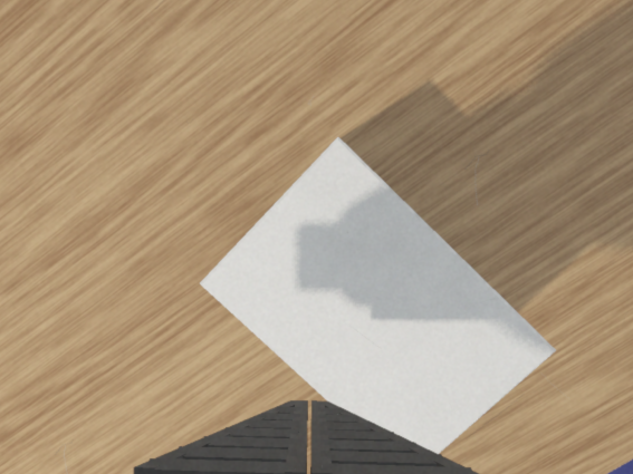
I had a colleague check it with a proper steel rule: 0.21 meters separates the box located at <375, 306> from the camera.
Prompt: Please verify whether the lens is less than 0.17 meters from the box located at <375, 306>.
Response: no

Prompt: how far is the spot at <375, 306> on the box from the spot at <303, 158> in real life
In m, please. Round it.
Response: Straight line: 0.13 meters.

